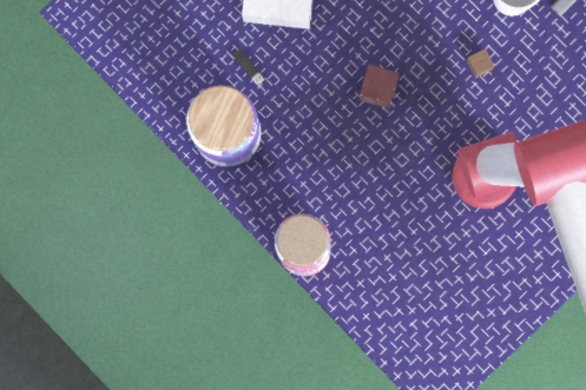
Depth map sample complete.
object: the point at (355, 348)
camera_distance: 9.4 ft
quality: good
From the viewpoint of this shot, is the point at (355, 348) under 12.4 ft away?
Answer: Yes
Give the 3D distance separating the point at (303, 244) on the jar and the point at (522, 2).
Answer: 1.5 ft
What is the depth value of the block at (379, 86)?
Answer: 7 ft
